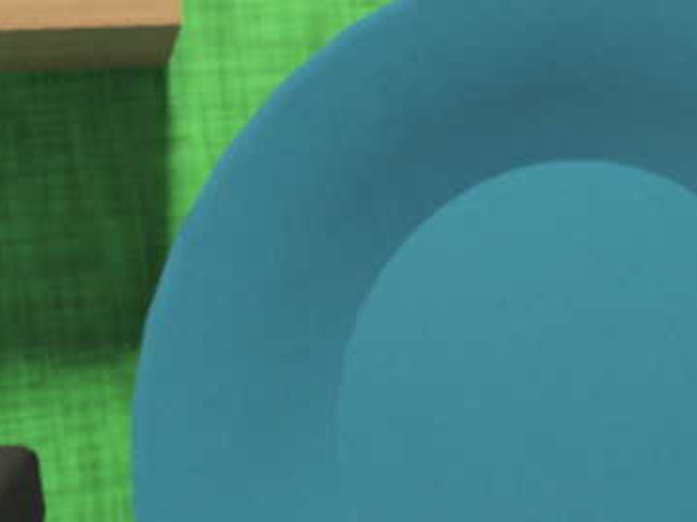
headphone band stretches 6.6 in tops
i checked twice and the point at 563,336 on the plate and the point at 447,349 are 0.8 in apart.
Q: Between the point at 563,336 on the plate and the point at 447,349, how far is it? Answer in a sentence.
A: The direct distance between the point at 563,336 on the plate and the point at 447,349 works out to 0.8 in.
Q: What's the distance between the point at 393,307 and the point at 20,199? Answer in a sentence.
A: In the real scene, the point at 393,307 and the point at 20,199 are separated by 2.4 in, point to point.
